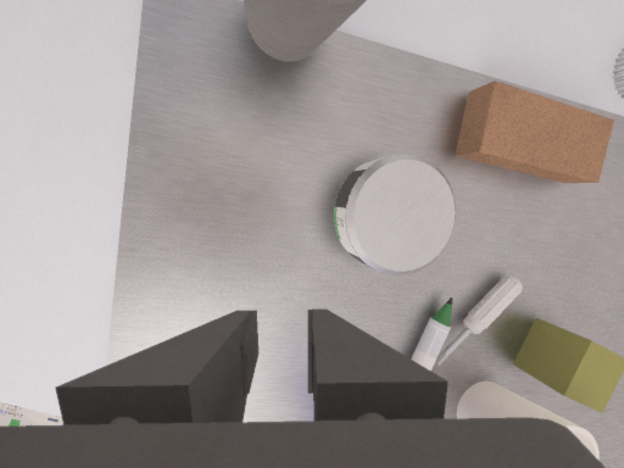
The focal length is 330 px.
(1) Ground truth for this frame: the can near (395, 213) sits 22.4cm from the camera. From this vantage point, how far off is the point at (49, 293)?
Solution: 21.4cm.
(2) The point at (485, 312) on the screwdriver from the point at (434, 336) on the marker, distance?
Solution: 5.1cm.
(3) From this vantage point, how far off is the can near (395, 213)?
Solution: 22.4cm.
